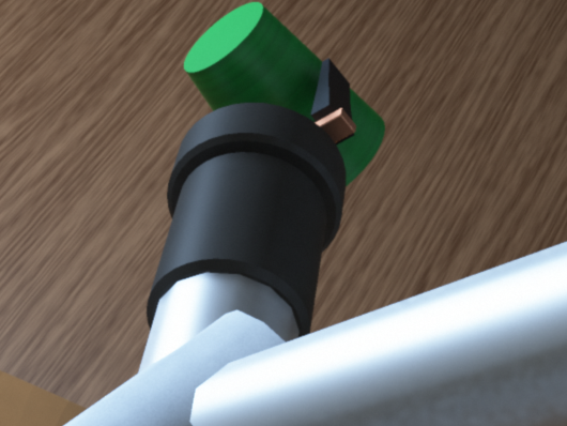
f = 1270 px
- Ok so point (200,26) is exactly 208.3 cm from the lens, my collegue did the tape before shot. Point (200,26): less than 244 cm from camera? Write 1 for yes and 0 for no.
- 1
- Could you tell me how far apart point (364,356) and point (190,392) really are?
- 5.7 cm
